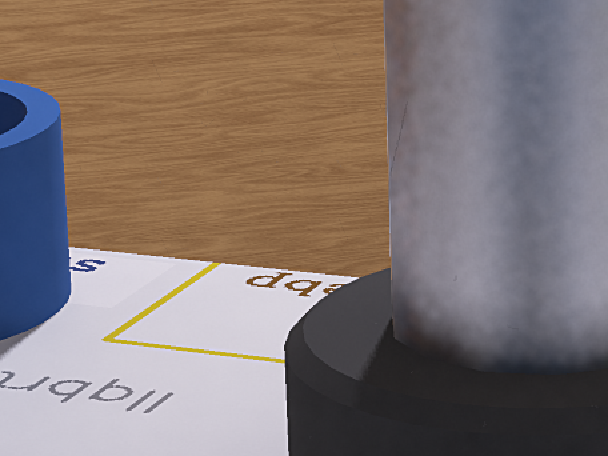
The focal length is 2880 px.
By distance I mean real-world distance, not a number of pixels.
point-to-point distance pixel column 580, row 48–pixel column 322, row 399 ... 88 millimetres
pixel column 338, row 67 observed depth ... 3526 millimetres
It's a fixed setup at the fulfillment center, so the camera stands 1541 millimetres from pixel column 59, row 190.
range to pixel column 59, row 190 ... 1541 millimetres
